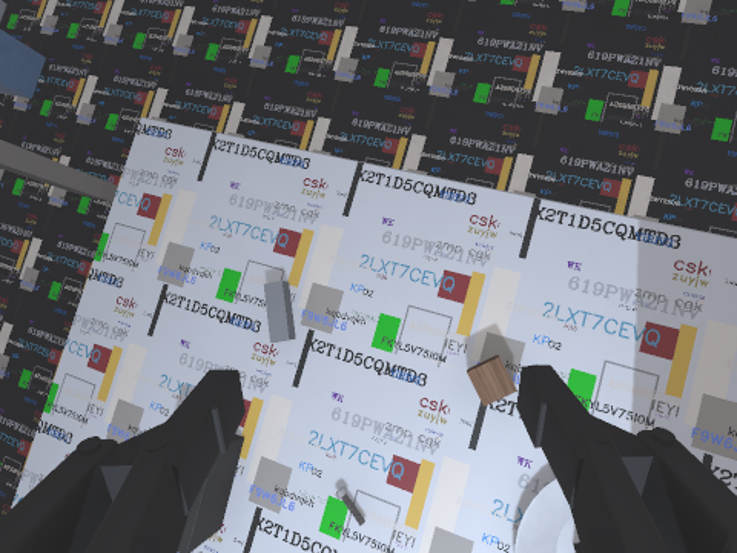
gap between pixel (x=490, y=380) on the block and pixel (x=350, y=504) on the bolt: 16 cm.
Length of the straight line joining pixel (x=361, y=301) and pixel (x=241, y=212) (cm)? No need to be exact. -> 15 cm
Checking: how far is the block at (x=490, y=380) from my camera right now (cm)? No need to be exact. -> Depth: 31 cm.
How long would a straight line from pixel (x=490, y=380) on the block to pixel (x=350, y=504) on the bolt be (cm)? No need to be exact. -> Straight line: 16 cm.
